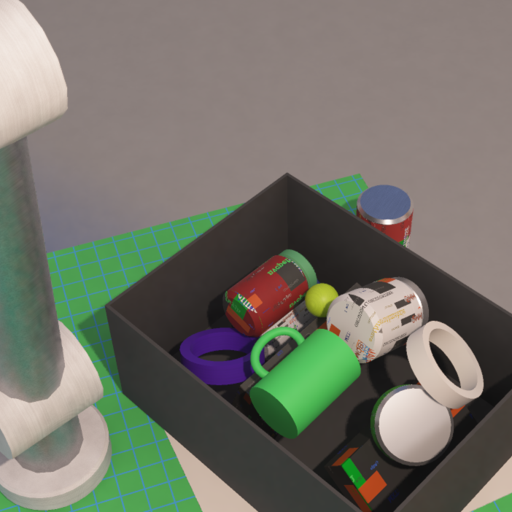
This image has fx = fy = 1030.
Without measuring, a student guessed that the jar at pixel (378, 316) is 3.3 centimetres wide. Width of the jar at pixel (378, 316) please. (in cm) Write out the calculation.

Depth ~ 113.1 cm
Endpoints: (363, 286), (393, 349)
Span in the image = sqrt((393 - 363)**2 + (349 - 286)**2) = 70 px
Actual span = depth * span in the image / focal length = 113.1 * 70 / 1030 = 7.7 cm
